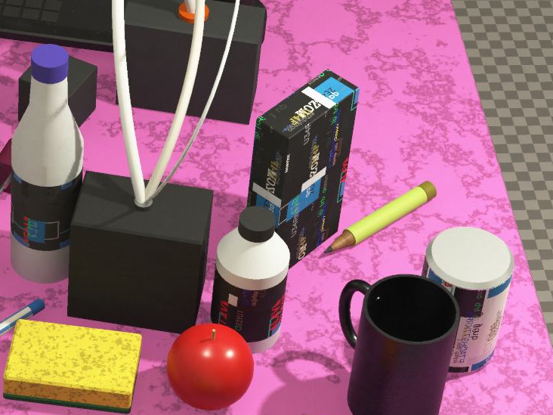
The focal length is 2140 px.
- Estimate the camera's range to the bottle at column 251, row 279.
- about 5.8 feet
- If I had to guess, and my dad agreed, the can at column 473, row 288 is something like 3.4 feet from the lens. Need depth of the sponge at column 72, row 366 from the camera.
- about 5.7 feet
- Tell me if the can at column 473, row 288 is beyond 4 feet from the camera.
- yes
